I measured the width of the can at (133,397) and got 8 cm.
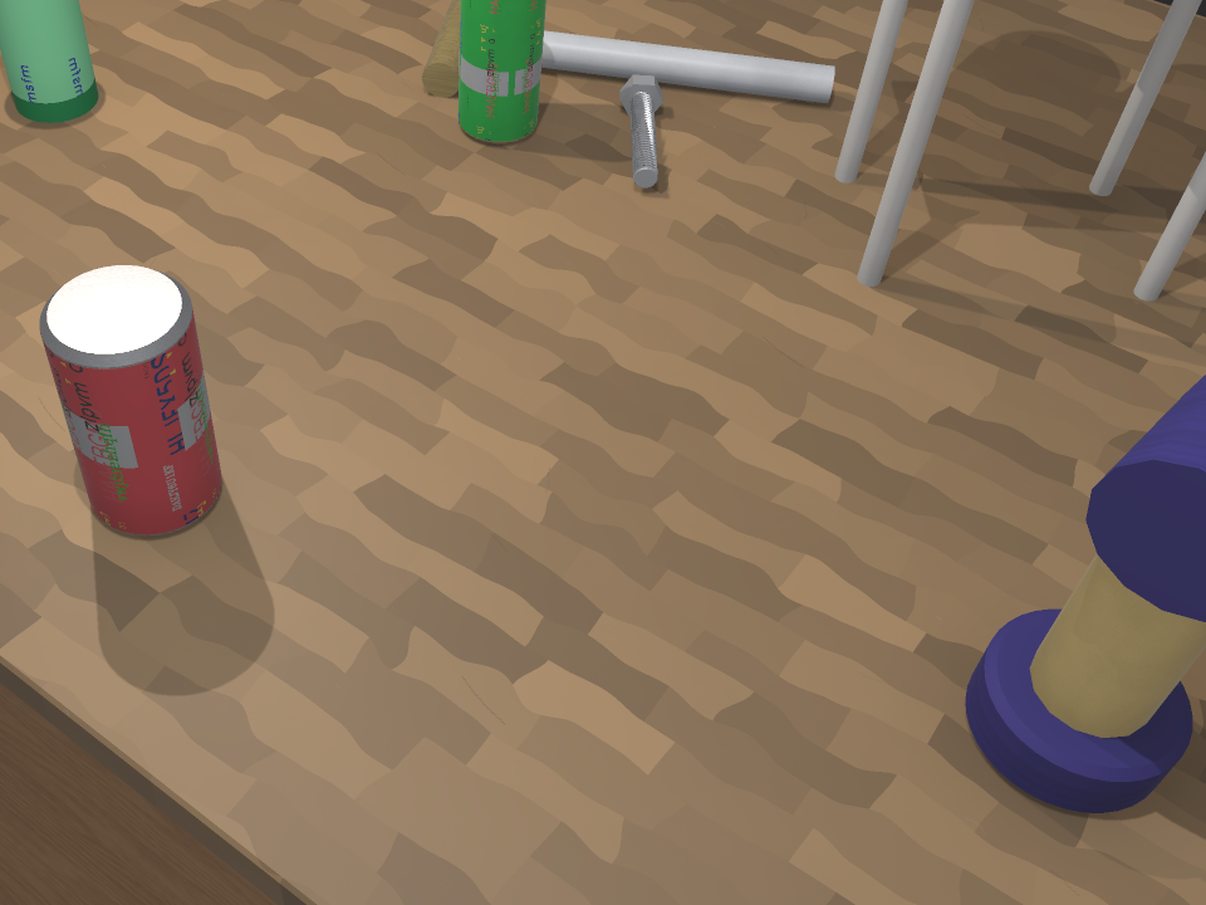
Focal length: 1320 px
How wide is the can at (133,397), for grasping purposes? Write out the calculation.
Physical size: about 8.0 cm (from the question)
No estimate is needed, so the answer is 8.0 cm.
